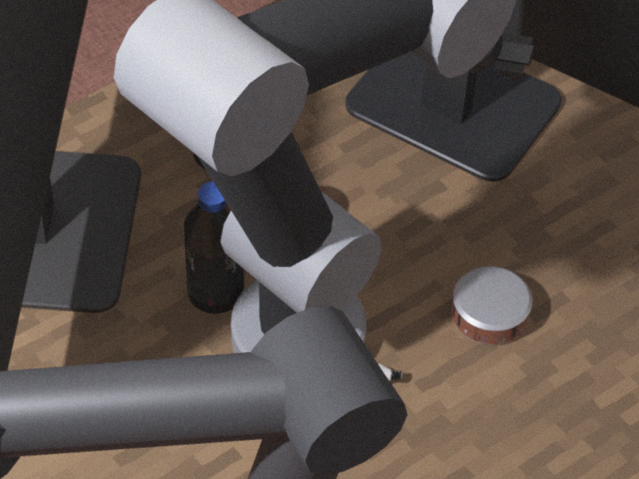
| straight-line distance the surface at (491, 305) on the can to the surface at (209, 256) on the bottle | 1 foot |
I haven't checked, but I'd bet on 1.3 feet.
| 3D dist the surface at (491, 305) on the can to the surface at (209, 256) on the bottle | 1 foot |
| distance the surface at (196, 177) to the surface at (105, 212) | 0.4 feet |
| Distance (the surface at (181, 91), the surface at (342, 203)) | 2.1 feet |
